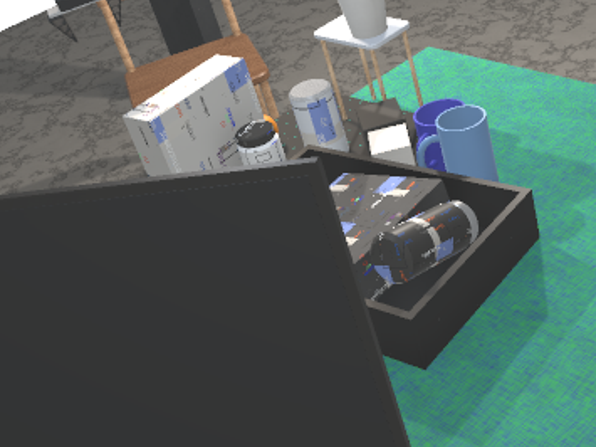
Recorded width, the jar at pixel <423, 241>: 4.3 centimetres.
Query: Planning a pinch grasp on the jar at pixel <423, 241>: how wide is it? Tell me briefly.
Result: 4.3 centimetres wide.
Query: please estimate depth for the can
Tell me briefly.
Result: Depth: 106.1 centimetres.
